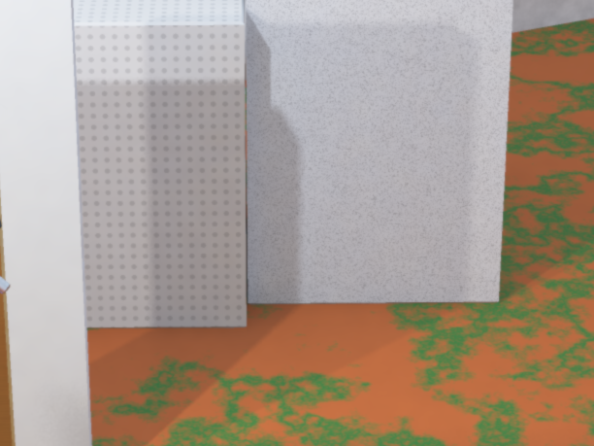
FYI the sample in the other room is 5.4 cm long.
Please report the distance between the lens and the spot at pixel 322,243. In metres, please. about 3.22 m
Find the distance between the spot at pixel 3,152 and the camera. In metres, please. about 2.57 m
